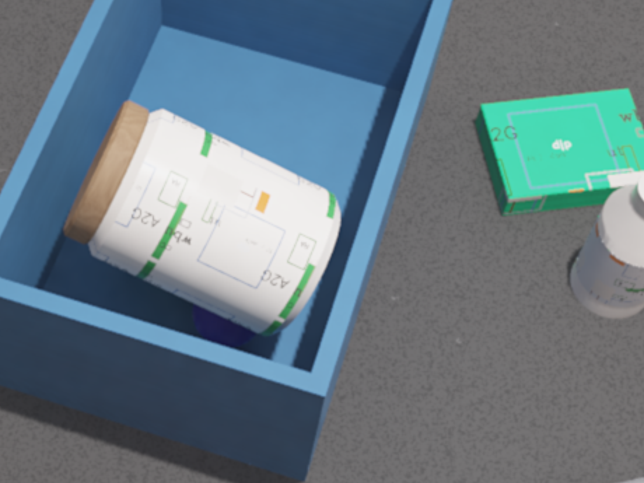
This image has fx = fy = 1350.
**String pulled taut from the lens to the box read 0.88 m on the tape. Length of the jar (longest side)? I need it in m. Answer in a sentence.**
It's 0.134 m long.

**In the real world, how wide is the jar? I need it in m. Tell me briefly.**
0.086 m wide.

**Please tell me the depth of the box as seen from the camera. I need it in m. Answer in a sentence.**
It's 0.88 m away.

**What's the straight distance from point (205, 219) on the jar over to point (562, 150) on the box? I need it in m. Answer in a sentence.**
It comes to 0.299 m.

